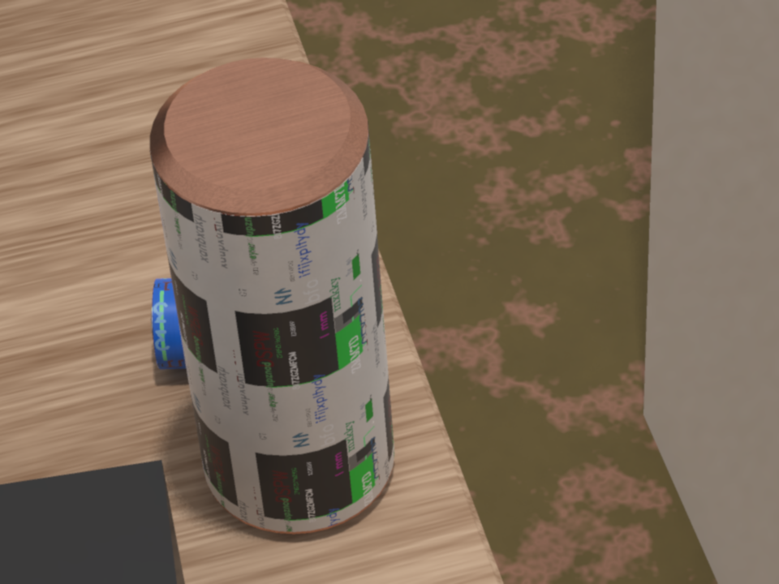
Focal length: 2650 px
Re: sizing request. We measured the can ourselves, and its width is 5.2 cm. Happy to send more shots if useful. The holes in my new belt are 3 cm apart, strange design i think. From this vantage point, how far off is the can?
64.3 cm
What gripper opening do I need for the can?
5.2 cm
